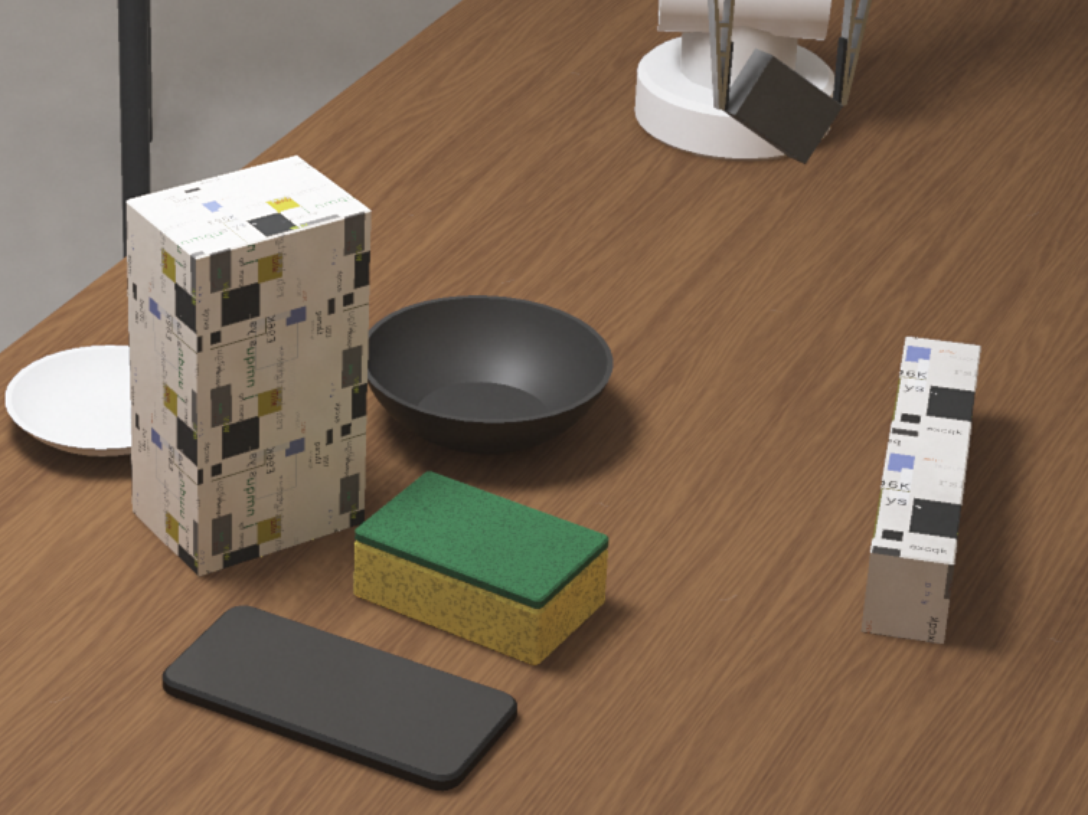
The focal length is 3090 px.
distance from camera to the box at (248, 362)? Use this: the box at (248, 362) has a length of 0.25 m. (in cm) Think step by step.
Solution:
Actual size ≈ 25.0 cm (from the question)
Endpoints: (247, 168), (255, 557)
Size in the image = √((255 − 247)² + (557 − 168)²) = 389 px
Distance = focal length × actual size ÷ size in the image = 3090 × 25.0 ÷ 389 = 198.6 cm
